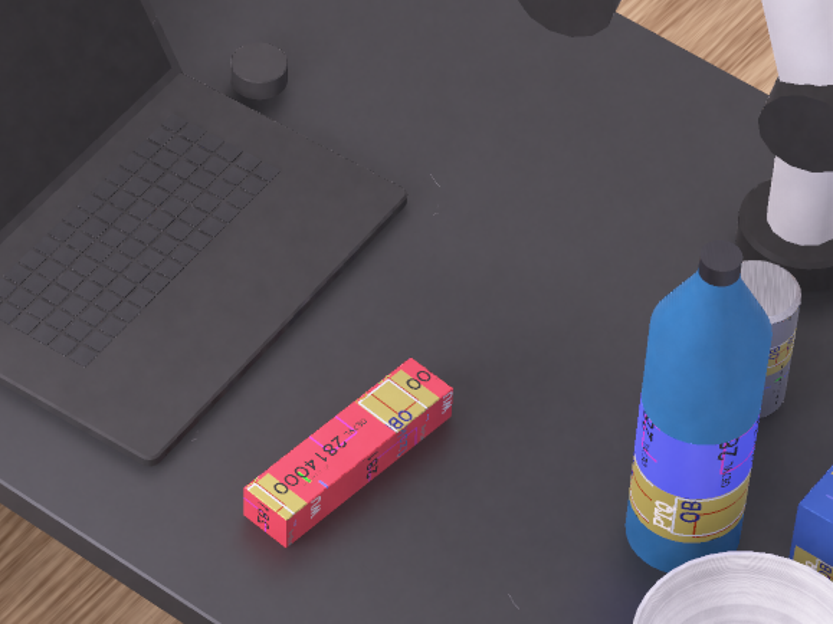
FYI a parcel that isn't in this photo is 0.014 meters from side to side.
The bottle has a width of 0.09 meters.
